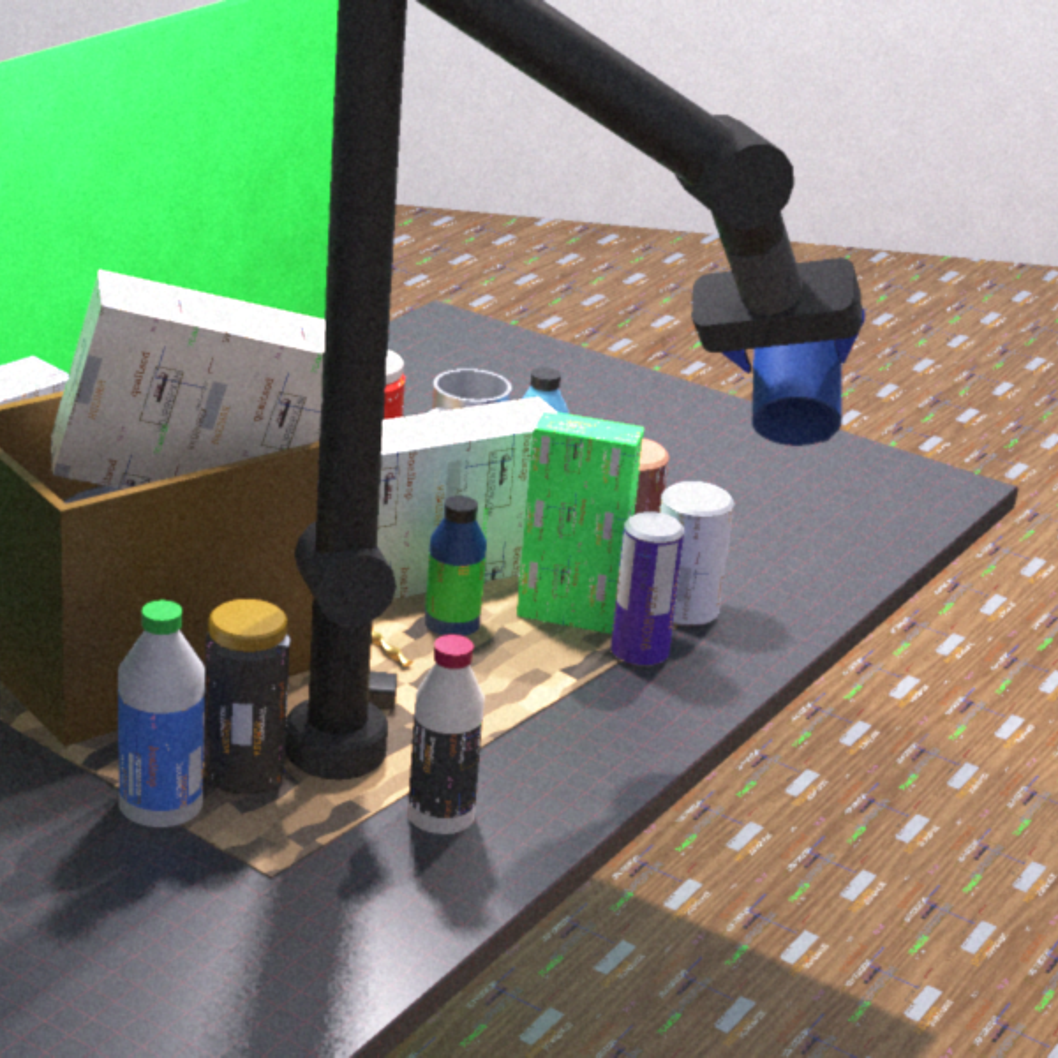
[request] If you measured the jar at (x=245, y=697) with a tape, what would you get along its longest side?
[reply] ~0.16 metres
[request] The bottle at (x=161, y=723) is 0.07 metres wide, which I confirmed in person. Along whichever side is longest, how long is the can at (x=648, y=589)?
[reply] ~0.15 metres
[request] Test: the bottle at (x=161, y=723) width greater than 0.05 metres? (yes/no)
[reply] Yes
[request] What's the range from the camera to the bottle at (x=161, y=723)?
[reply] ~1.87 metres
